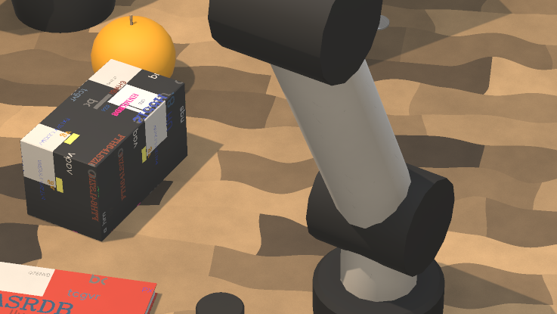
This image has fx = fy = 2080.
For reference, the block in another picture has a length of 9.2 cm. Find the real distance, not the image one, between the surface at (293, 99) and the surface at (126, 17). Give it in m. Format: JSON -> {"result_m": 0.47}
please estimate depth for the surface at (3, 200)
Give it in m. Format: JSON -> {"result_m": 1.72}
